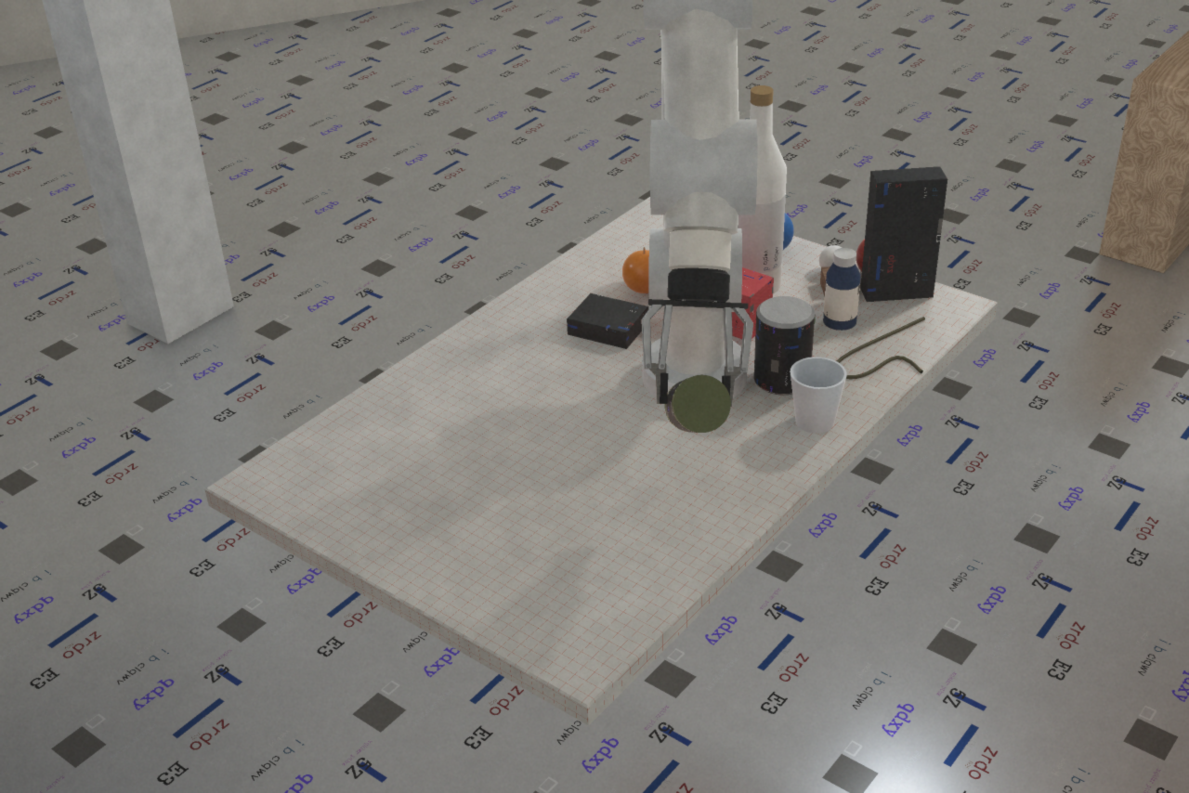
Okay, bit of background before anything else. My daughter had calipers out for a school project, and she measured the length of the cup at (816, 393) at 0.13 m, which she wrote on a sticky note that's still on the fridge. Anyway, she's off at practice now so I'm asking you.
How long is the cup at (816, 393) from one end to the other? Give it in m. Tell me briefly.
It's 0.13 m long.
